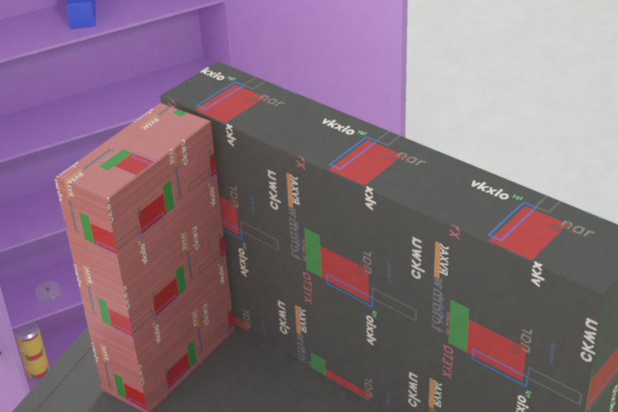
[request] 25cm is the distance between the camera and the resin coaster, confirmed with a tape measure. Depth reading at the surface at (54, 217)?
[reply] approx. 225cm
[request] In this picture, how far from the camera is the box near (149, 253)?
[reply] approx. 64cm
